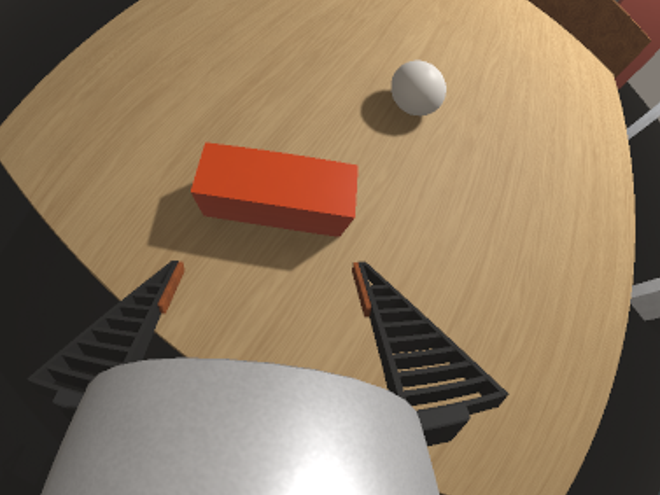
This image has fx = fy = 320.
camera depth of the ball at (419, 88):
303 millimeters
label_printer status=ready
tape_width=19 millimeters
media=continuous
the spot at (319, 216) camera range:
253 millimeters
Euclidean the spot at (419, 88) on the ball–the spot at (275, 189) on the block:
198 millimeters
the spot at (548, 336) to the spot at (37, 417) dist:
1711 millimeters
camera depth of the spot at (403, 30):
408 millimeters
